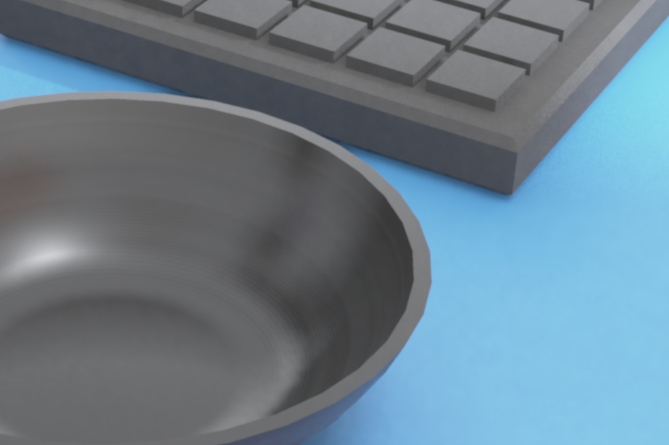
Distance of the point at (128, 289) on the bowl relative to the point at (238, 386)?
About 3.5 centimetres, straight-line.
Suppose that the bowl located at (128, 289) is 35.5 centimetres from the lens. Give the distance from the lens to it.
35.5 centimetres, going by the figure you gave.
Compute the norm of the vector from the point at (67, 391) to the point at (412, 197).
9.8 centimetres
